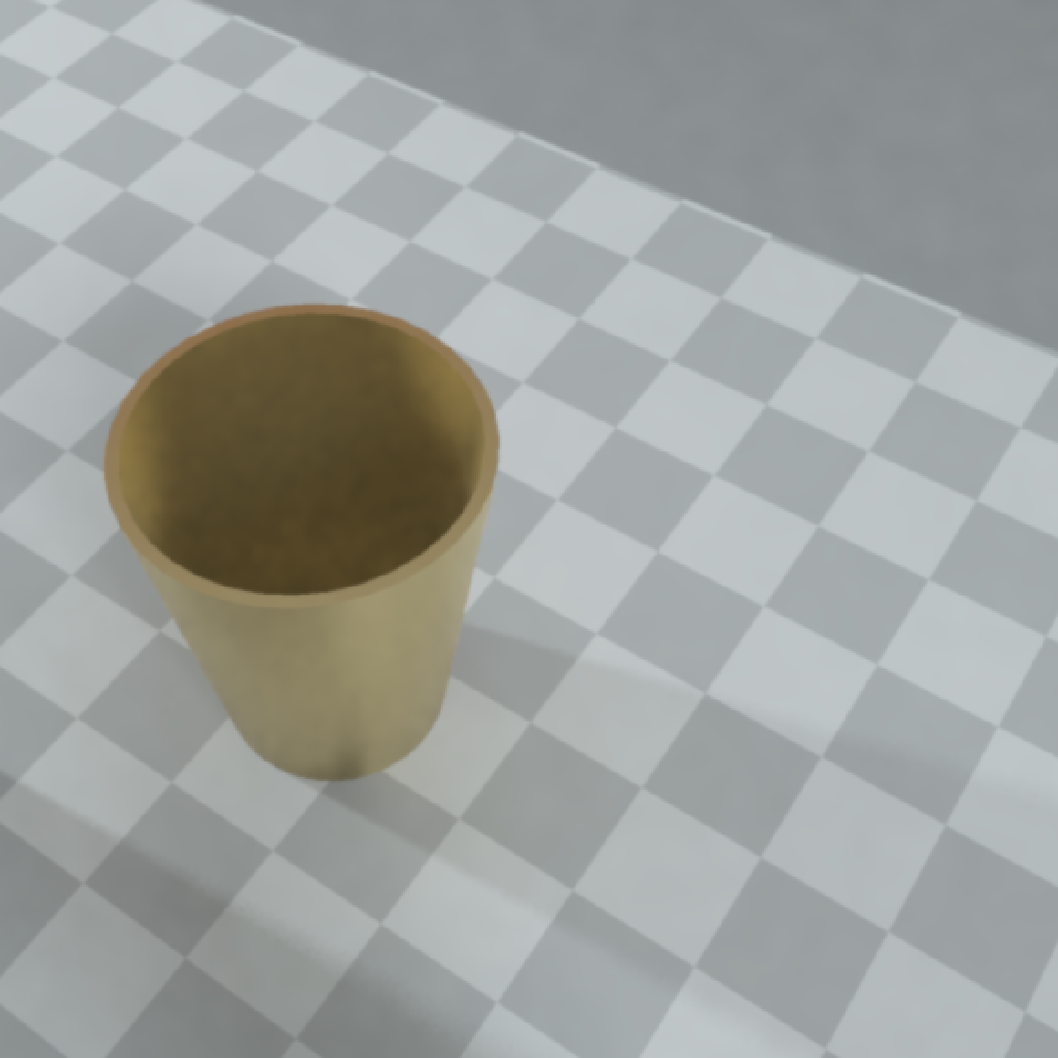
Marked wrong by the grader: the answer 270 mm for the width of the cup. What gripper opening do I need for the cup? Around 78 mm
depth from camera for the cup Around 364 mm
